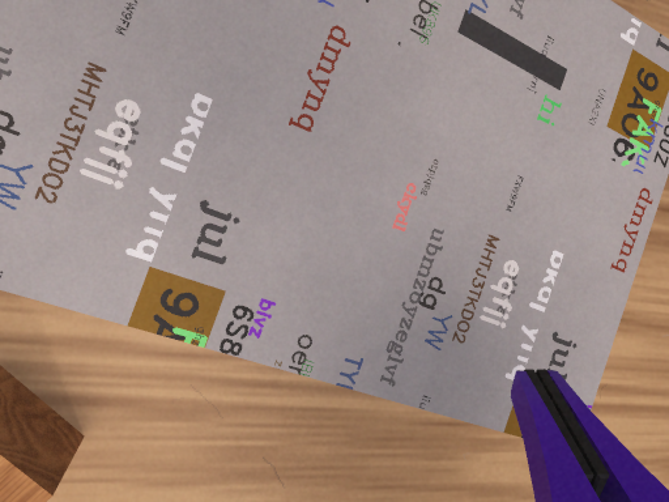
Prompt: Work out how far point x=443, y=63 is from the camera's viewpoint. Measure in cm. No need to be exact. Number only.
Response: 15

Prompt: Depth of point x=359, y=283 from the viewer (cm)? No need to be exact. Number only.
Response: 14

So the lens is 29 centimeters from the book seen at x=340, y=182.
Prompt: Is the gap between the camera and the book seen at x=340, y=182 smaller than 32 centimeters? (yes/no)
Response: Yes

